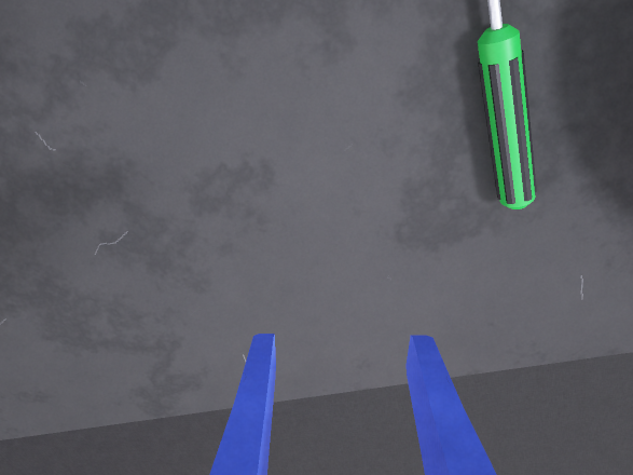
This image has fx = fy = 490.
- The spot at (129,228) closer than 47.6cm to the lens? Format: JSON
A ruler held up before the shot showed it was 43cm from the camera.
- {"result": true}
